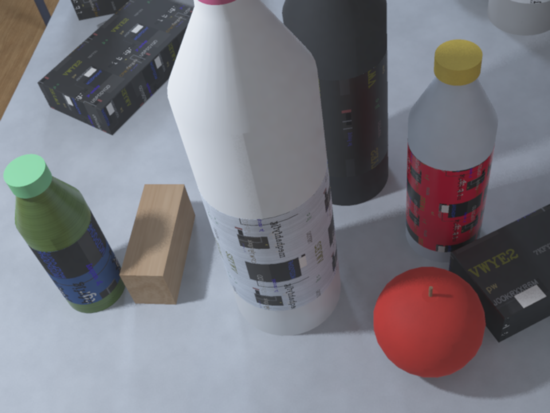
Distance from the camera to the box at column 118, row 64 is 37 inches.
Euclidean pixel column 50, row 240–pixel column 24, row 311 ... 6 inches
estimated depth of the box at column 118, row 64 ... 37 inches
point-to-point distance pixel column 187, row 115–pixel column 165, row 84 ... 19 inches
